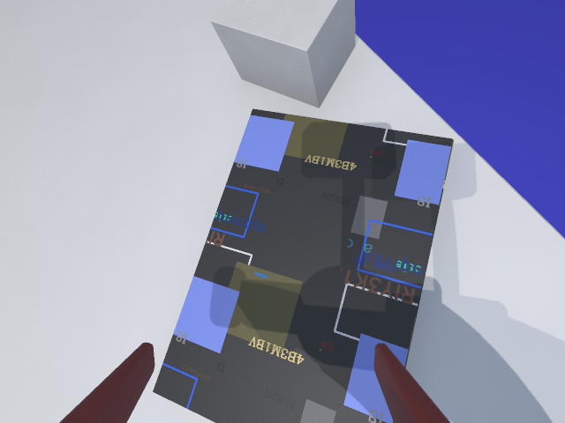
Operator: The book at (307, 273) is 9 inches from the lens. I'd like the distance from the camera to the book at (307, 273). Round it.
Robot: 9 inches
